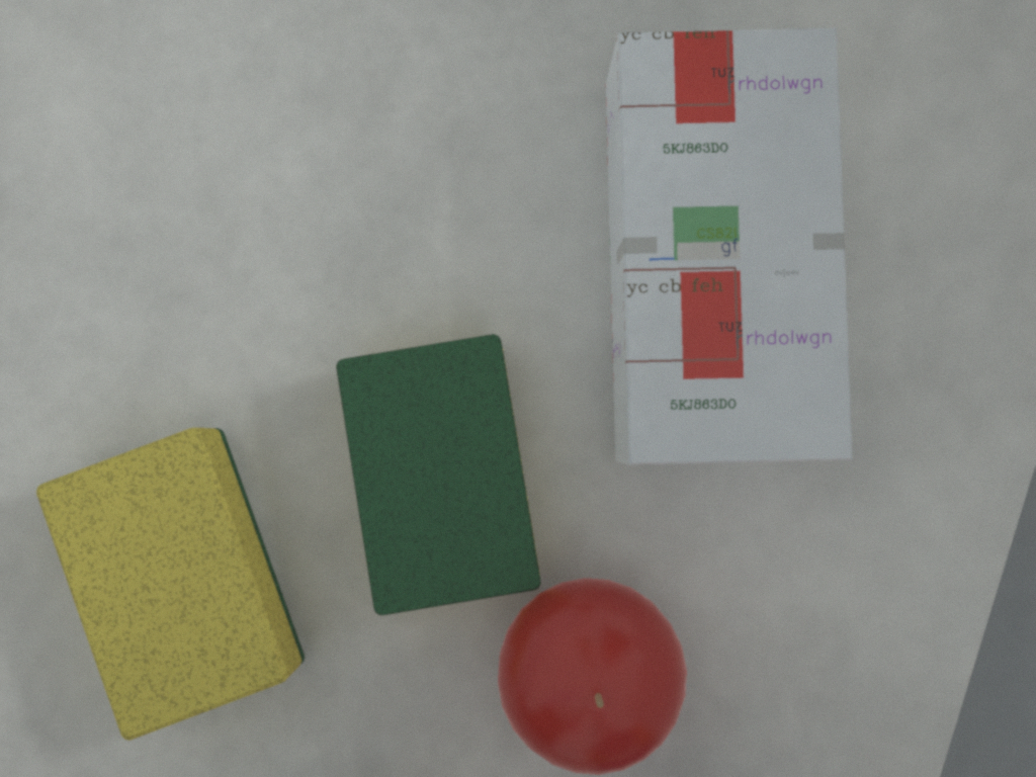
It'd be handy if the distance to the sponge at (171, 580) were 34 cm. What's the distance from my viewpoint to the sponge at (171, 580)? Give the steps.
Physical span ≈ 11.0 cm
Edge pixels: (125, 452), (217, 707)
Apparent span = sqrt((217 - 125)^2 + (707 - 452)^2) = 271 px
Focal length ≈ 990 px
Distance = focal length * physical span / apparent span = 990 * 11.0 / 271 = 40.2 cm
